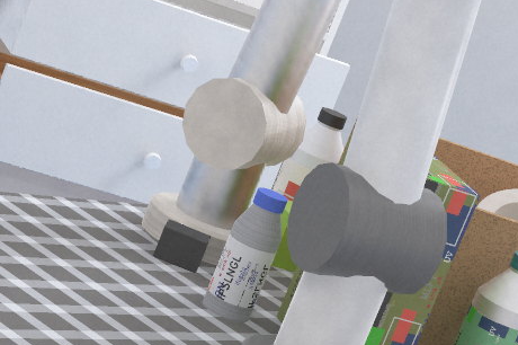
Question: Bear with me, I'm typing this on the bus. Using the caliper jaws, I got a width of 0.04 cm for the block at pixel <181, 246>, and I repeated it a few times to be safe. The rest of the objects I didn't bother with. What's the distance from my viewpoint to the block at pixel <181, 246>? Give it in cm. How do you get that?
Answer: 0.04 cm can't be right, so I'll go by the picture.
True size ≈ 4.5 cm
Opposite edges: (160, 237), (202, 254)
Size in the image = √((202 - 160)² + (254 - 237)²) = 45 px
Focal length ≈ 2160 px
Depth = focal length × true size / size in the image = 2160 × 4.5 / 45 = 216.0 cm
